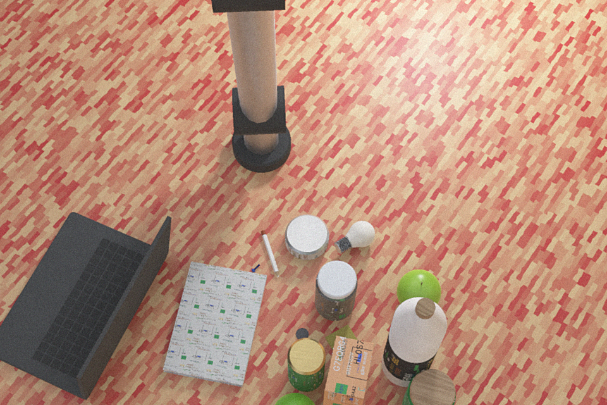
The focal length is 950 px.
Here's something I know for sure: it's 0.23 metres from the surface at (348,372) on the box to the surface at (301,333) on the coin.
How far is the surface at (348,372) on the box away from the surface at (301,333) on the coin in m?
0.23 metres

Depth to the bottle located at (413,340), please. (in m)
1.58 metres

